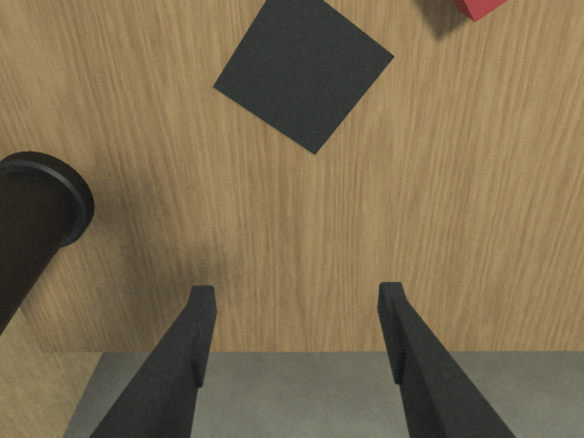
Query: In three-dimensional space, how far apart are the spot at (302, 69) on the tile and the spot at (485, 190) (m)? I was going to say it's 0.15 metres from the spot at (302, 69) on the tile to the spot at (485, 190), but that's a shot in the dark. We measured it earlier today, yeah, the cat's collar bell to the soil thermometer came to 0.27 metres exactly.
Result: 0.187 metres
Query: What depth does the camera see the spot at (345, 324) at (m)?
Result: 0.502 metres
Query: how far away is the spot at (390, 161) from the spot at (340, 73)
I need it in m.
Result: 0.085 metres
